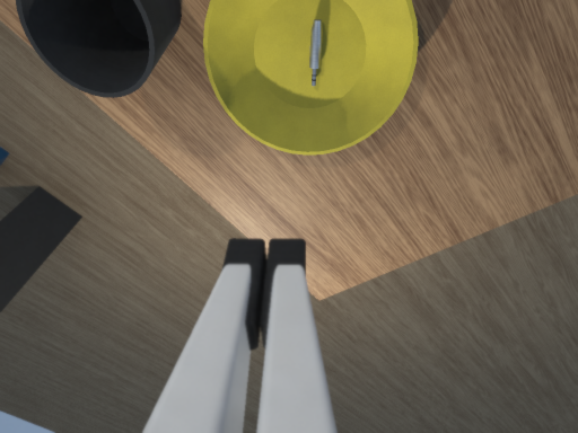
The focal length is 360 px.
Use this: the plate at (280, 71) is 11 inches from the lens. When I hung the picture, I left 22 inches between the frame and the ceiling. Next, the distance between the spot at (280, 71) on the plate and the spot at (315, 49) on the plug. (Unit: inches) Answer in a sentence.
I get 1.3 inches.

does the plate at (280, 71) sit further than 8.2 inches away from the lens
yes

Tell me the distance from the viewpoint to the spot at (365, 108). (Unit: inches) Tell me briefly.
11.1 inches from the camera.

